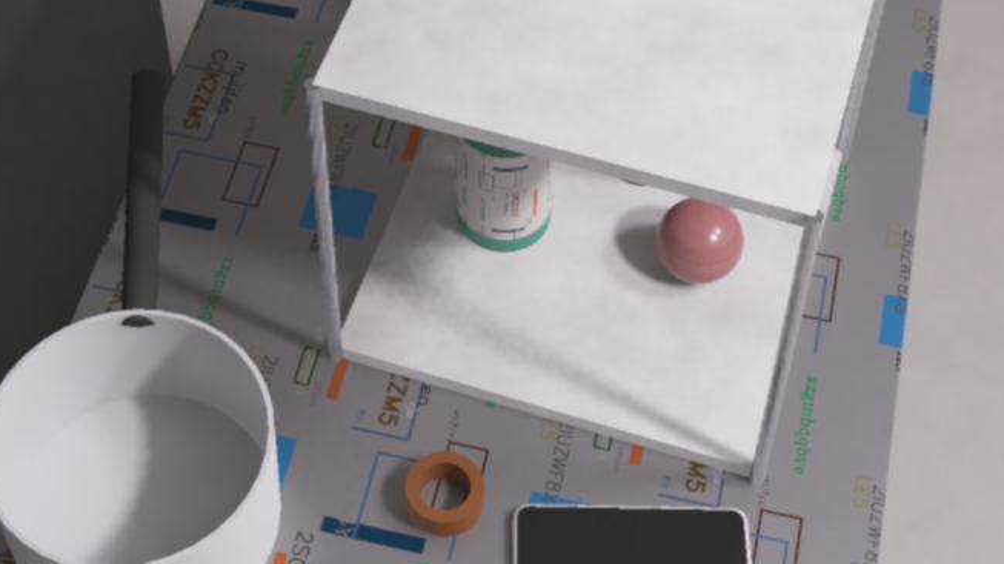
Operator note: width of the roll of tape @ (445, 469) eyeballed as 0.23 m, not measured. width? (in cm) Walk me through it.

Distance ~ 124.8 cm
Endpoints: (406, 493), (483, 493)
Apparent size = 483 - 406 = 77 px
Focal length ~ 2060 px
True size = distance * apparent size / focal length = 124.8 * 77 / 2060 = 4.7 cm
